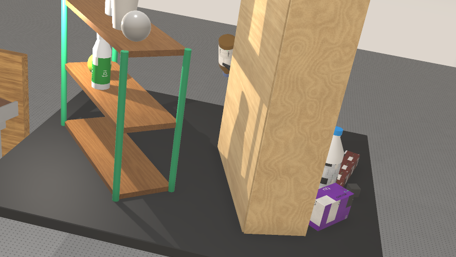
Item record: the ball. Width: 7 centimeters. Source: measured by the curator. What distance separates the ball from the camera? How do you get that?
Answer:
Physical size = 7.0 cm, as given
Endpoints: (121, 26), (150, 26)
Size in the image = 150 - 121 = 29 px
Focal length ≈ 550 px
Depth = focal length × physical size / size in the image = 550 × 7.0 / 29 = 132.8 cm
